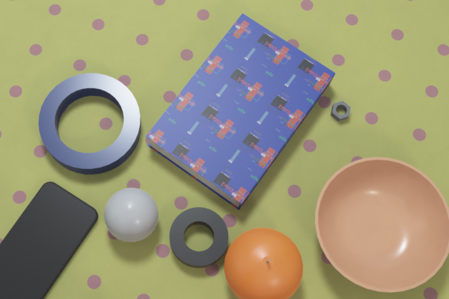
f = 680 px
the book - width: 127 millimetres.
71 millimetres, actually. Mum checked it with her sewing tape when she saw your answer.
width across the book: 71 millimetres.
